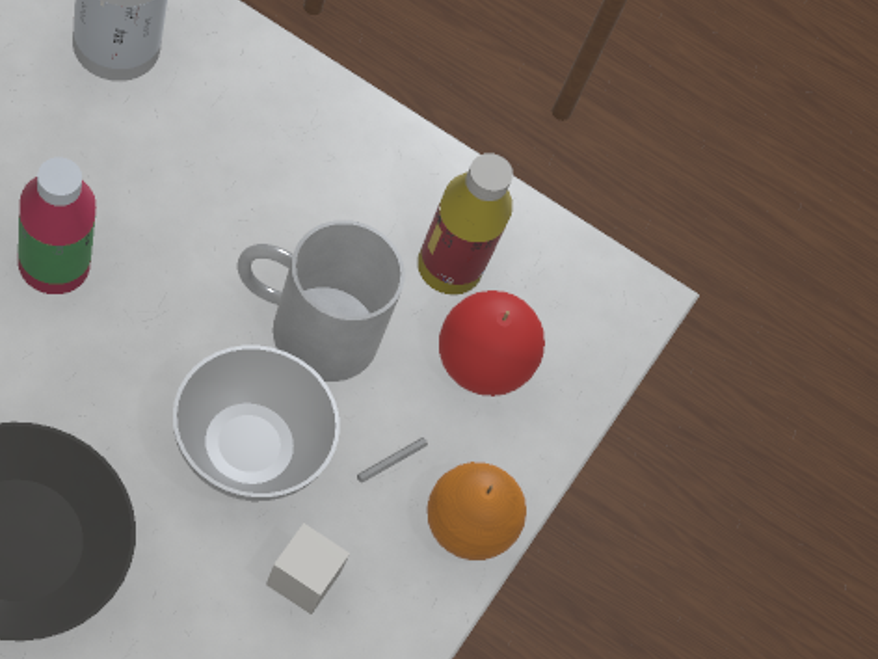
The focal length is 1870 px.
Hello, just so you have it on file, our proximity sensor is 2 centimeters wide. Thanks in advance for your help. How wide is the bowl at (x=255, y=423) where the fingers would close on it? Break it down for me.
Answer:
Distance from the camera ≈ 131.1 cm
Edge pixels: (173, 423), (339, 423)
Size in pixels = 339 - 173 = 166 px
Real size = distance from the camera × size in pixels / focal length = 131.1 × 166 / 1870 = 11.6 cm
